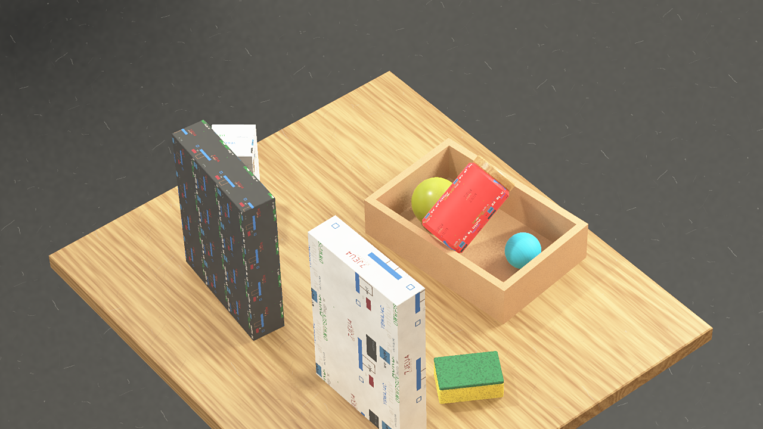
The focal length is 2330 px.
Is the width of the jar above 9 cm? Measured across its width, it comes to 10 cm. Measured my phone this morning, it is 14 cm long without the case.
Yes

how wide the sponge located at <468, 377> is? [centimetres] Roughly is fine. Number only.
9

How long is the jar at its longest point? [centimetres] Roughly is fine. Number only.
17

